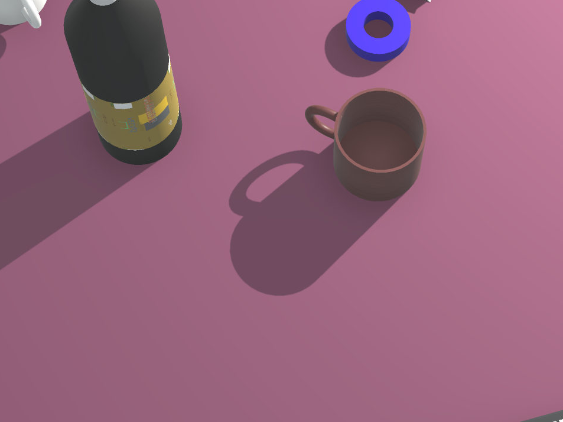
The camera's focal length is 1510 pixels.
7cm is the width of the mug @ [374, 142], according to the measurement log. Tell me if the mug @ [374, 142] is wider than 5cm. Yes
